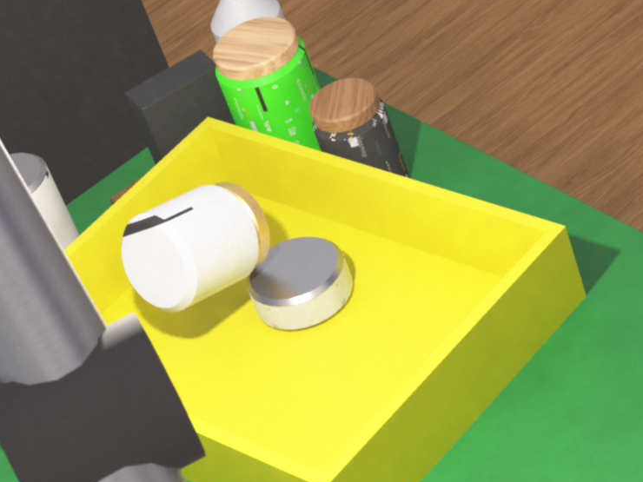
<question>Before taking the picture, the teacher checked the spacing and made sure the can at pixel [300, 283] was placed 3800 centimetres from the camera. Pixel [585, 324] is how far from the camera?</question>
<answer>approximately 176.1 centimetres</answer>
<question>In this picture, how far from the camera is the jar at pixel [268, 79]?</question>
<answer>approximately 194.7 centimetres</answer>
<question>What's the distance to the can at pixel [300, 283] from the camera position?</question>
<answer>3800 centimetres can't be right. It looks like about 184 centimetres.</answer>
